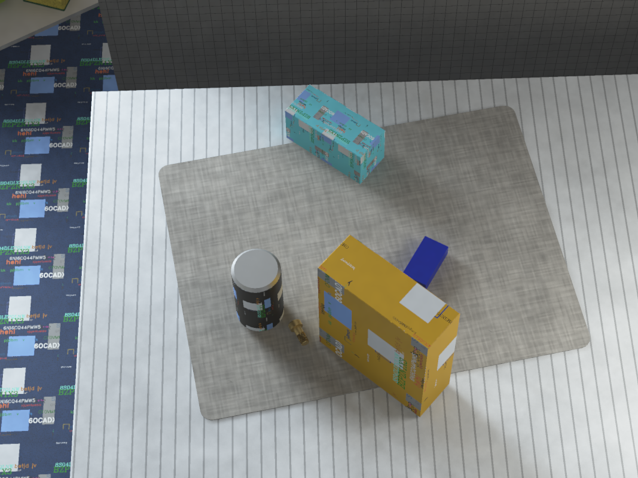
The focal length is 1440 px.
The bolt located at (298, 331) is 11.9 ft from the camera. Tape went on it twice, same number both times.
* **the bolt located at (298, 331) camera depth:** 11.9 ft
